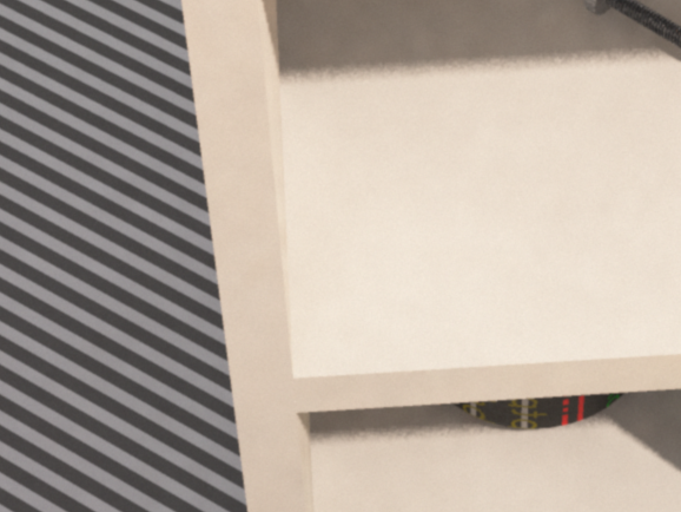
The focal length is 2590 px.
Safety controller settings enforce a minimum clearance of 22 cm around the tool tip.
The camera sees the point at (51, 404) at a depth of 80 cm.
